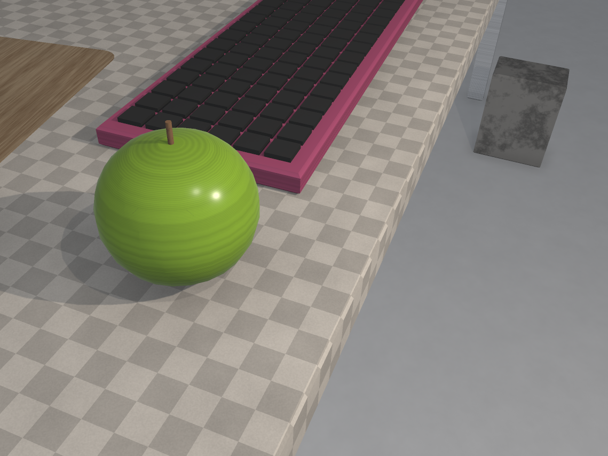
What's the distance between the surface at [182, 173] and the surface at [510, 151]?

155.9 cm

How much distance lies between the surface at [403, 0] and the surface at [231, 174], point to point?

35.7 cm

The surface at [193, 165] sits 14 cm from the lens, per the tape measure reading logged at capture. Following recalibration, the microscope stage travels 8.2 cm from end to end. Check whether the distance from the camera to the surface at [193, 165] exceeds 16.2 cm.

no

